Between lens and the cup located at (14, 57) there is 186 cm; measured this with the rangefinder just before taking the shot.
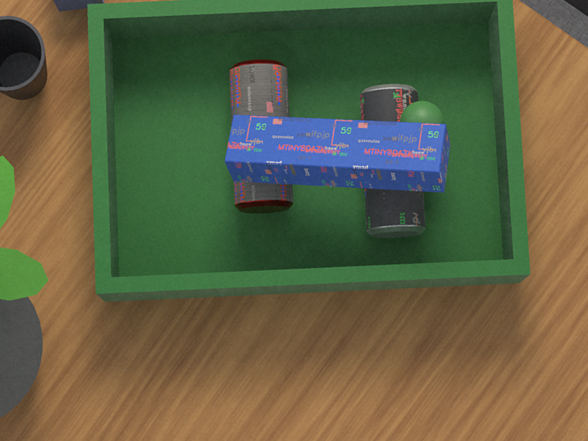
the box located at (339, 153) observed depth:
171 cm
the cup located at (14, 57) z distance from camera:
186 cm
